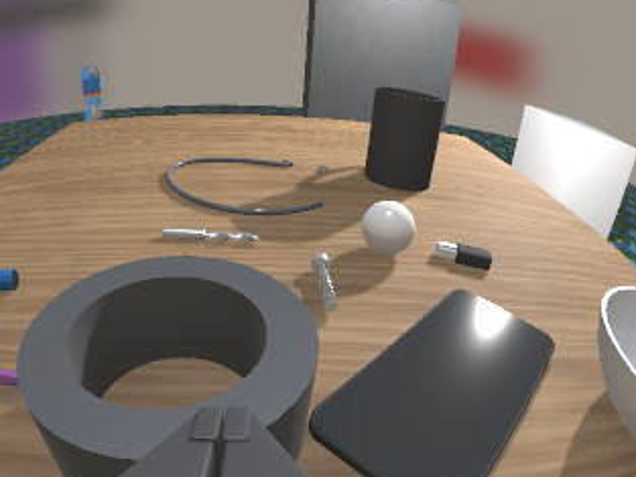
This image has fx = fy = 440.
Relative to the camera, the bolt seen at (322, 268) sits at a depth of 10.9 inches.
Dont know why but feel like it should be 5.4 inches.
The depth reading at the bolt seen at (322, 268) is 10.9 inches.
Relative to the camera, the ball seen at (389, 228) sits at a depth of 11.9 inches.
